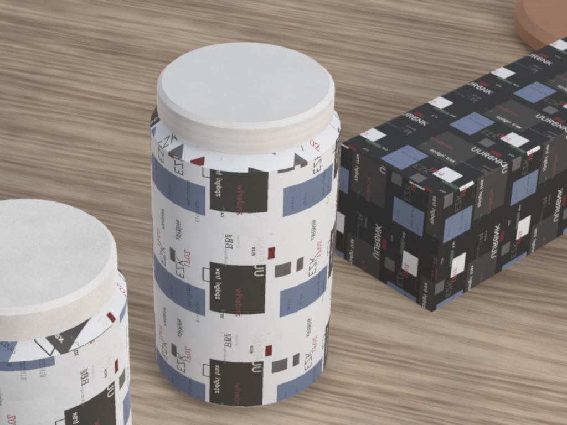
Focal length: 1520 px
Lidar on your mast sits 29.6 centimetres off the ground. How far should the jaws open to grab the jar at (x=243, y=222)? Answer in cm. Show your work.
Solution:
Depth ≈ 65.8 cm
Edge pixels: (152, 224), (334, 224)
Size in pixels = 334 − 152 = 182 px
Actual size = depth × size in pixels / focal length = 65.8 × 182 / 1520 = 7.9 cm
